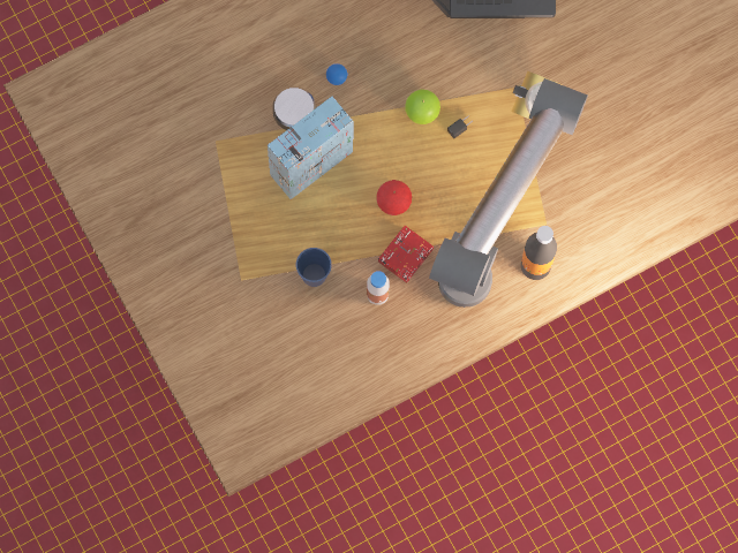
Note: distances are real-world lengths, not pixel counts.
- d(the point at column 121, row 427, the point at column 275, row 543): 1.4 feet
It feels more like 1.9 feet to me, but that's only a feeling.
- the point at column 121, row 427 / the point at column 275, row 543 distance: 1.4 feet
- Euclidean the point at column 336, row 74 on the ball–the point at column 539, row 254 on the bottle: 1.9 feet
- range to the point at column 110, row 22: 18.6 feet
